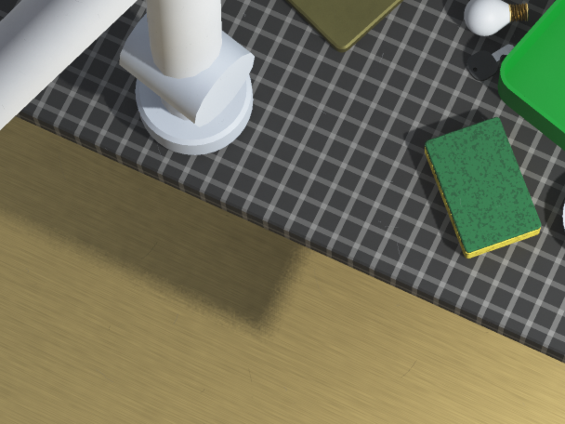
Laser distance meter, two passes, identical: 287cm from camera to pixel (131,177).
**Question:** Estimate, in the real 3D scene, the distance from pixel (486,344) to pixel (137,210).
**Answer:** 45cm

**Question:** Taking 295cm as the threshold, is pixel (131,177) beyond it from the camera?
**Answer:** nope

